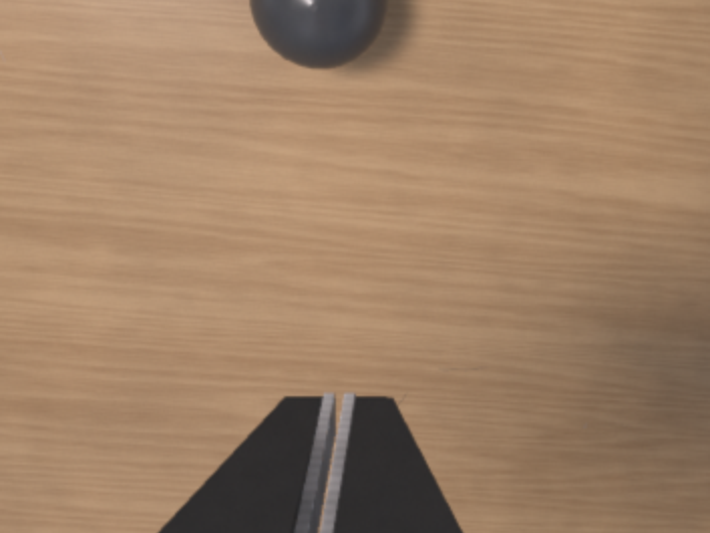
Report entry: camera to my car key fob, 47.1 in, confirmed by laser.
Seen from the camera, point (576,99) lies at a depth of 12 in.
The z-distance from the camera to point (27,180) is 12.8 in.
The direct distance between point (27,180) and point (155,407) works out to 3.6 in.
